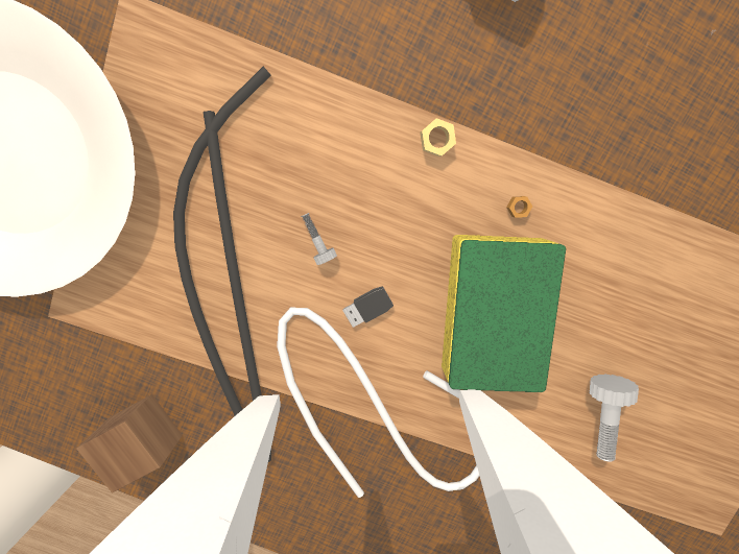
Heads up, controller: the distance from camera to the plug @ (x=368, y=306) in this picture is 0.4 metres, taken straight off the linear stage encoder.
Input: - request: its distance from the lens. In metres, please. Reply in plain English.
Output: The stated value is 0.4 metres.
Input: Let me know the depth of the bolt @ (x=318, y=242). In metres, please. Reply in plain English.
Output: 0.384 metres.
